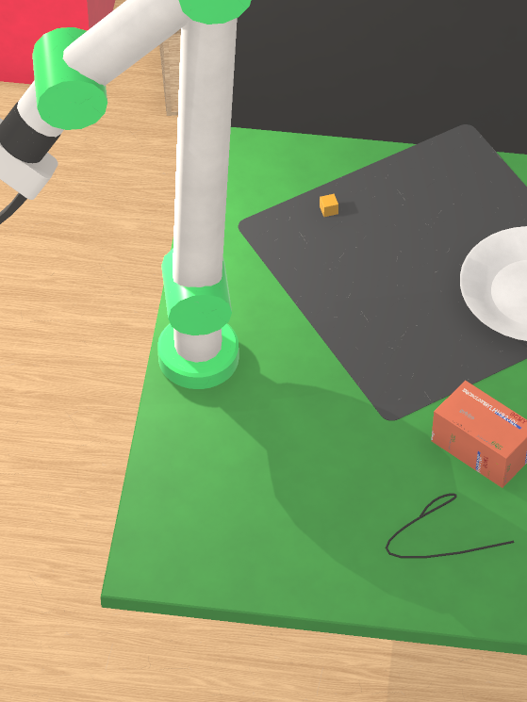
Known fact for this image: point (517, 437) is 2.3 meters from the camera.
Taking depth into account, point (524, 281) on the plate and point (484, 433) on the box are 0.24 meters apart.
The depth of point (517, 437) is 2.3 meters.
